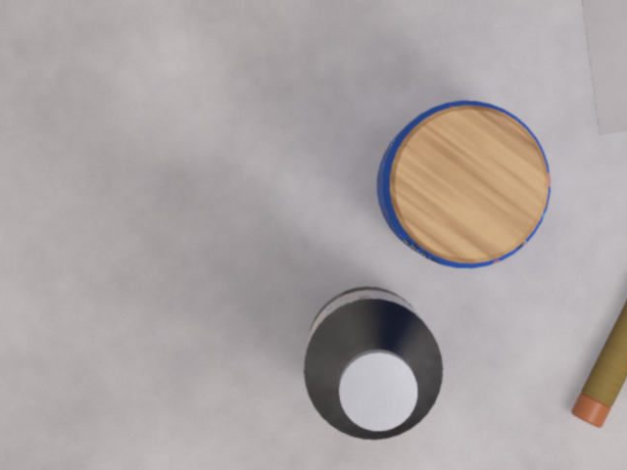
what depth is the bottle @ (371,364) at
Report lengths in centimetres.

76.4 cm

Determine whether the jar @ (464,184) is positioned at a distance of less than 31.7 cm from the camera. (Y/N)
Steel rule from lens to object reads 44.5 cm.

N

